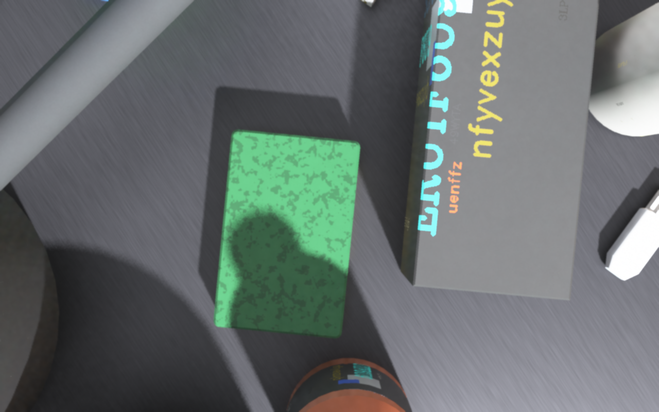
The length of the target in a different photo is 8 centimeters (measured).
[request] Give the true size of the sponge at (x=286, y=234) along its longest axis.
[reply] about 8.9 centimeters
